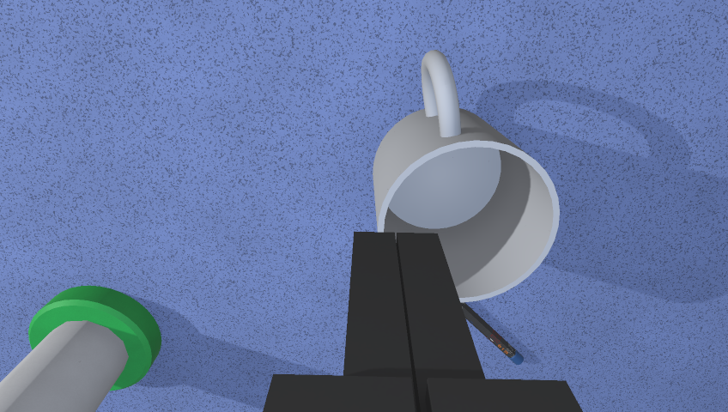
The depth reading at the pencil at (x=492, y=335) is 32 cm.
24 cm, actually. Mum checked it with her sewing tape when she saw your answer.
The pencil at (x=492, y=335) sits 24 cm from the camera.
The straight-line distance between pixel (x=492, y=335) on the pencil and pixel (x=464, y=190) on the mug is 9 cm.
